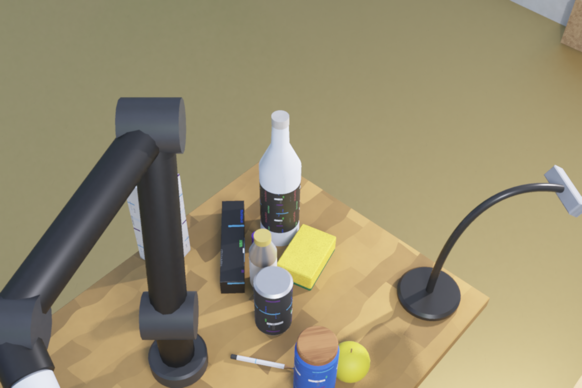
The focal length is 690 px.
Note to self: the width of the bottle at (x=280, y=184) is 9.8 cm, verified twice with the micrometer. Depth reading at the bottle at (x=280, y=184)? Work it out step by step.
True span = 9.8 cm (your figure)
Endpoints: (259, 178), (300, 178)
Span in the image = 300 − 259 = 41 px
Depth = focal length × true span / span in the image = 690 × 9.8 / 41 = 164.9 cm
